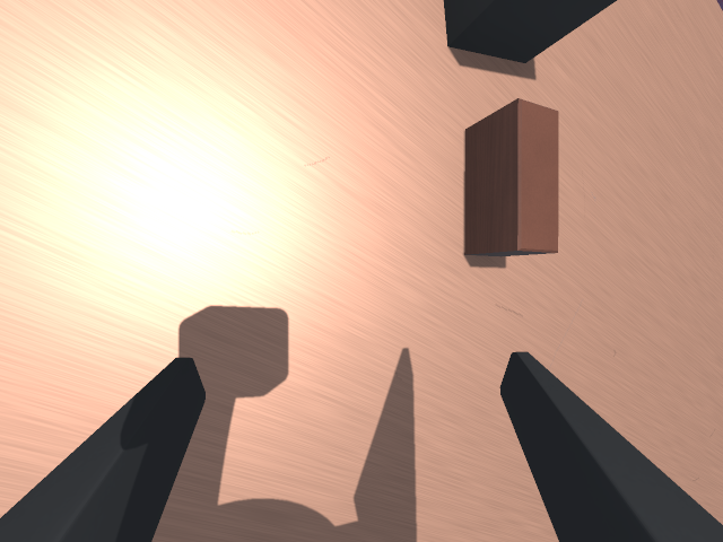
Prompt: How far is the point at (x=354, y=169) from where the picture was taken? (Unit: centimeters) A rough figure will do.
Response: around 15cm

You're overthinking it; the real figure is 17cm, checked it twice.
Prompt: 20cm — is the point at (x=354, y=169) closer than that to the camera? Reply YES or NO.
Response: YES

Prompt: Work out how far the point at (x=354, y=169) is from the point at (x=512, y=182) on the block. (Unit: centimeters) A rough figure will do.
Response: around 8cm

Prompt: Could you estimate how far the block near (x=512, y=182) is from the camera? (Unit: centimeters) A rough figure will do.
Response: around 17cm

